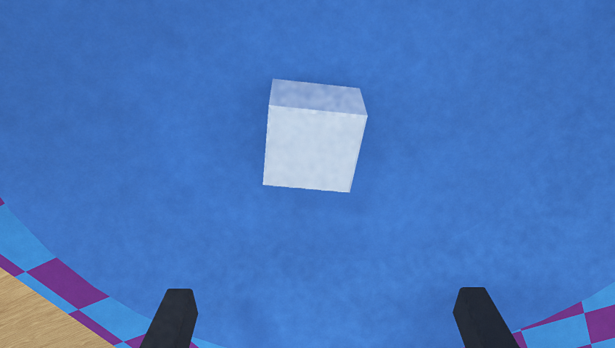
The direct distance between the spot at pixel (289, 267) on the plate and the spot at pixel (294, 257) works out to 5 millimetres.
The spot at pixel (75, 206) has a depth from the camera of 136 millimetres.
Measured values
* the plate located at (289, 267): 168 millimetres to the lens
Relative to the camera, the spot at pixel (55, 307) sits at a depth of 1636 millimetres.
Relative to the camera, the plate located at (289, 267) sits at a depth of 168 millimetres.
